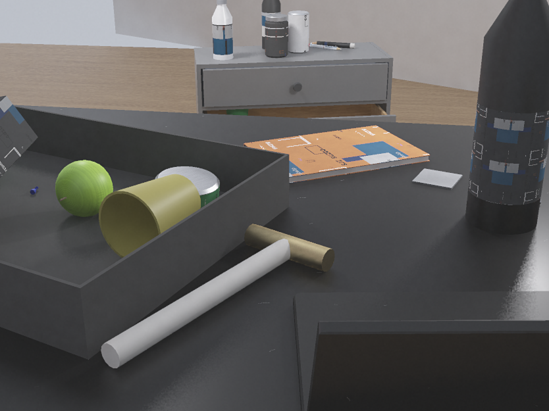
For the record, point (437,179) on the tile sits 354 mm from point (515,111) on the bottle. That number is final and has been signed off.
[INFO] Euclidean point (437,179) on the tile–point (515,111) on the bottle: 354 mm
